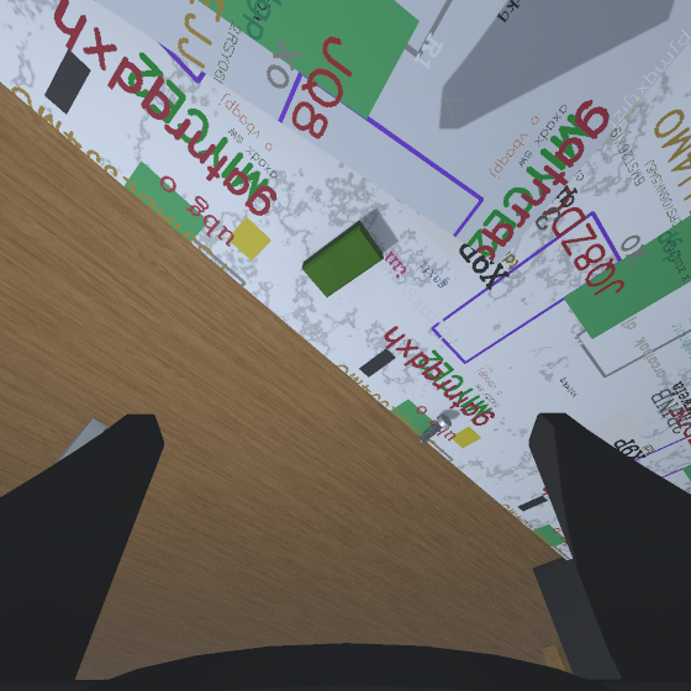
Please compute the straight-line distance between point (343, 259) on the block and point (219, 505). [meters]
1.573
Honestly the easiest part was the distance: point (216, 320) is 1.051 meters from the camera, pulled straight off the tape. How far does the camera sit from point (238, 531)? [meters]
1.628
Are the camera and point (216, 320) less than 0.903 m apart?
Nope.
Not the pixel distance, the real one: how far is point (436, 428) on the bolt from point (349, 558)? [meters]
1.722
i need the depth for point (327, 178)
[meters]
0.198
